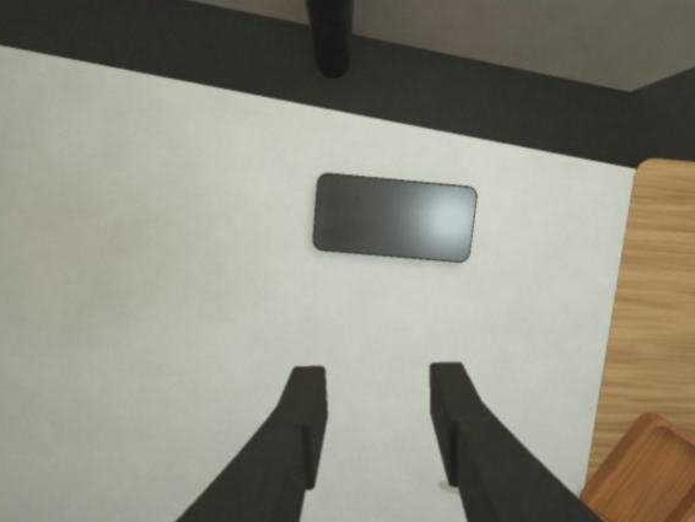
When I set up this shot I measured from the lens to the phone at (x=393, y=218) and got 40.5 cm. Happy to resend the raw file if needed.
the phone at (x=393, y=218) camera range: 40.5 cm
